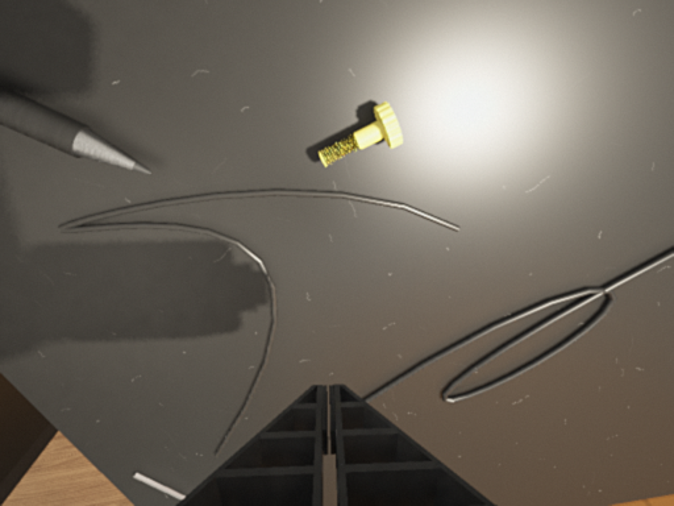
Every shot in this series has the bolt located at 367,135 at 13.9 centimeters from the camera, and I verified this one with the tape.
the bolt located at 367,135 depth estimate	13.9 centimeters
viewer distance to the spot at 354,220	17.1 centimeters
